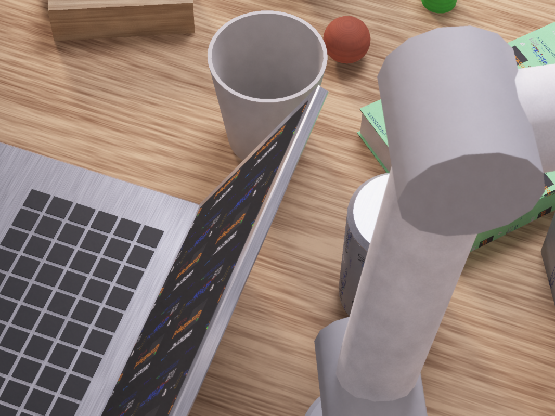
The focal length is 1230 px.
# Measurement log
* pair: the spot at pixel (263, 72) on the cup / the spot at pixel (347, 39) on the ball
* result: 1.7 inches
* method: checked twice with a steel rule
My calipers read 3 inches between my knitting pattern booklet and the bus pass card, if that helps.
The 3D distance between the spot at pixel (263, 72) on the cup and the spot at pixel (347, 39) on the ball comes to 1.7 inches.
